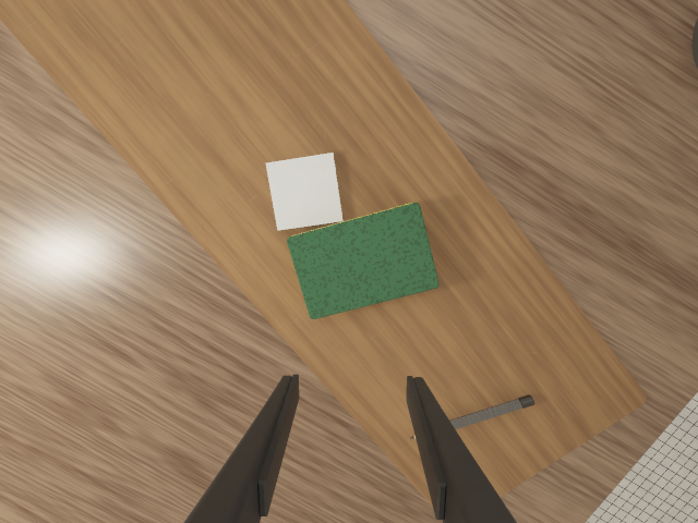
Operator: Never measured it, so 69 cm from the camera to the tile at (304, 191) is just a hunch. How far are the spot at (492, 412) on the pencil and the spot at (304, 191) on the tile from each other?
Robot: 26.1 cm
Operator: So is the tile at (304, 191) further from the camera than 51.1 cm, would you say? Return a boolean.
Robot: false
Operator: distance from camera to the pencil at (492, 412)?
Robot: 32.2 cm
